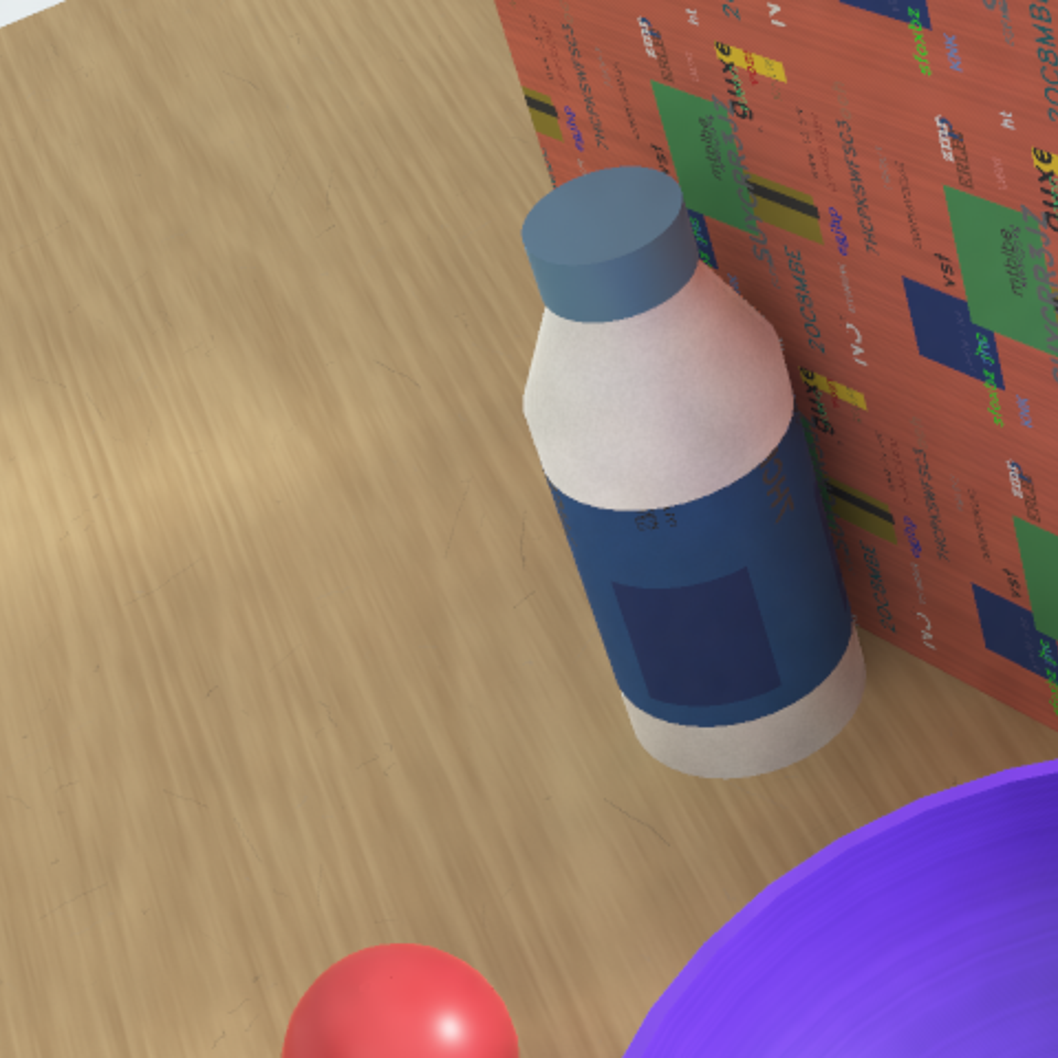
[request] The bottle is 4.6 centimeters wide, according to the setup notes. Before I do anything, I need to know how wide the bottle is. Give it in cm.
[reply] 4.6 centimetres.
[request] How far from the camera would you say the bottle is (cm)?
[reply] Roughly 47.1 centimetres.
